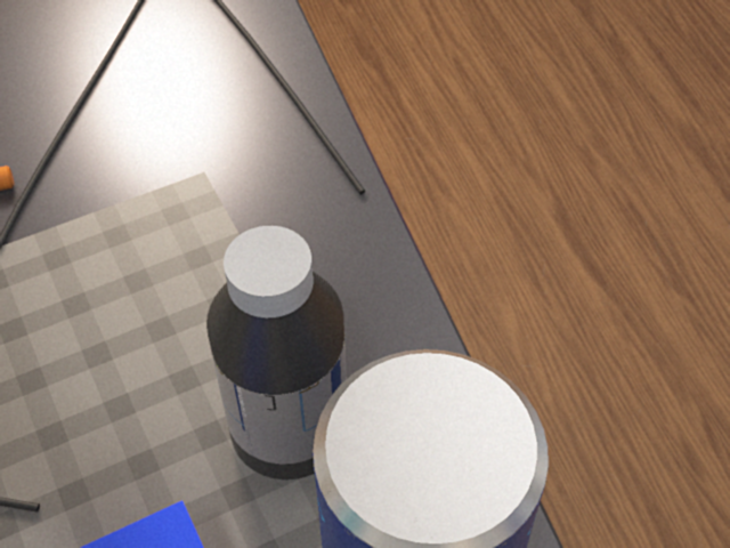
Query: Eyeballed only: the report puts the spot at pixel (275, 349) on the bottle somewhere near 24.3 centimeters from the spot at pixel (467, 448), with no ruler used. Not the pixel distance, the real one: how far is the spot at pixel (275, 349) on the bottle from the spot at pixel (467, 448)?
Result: 8.1 centimeters
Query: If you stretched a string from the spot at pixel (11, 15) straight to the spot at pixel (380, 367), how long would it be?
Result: 38.3 centimeters
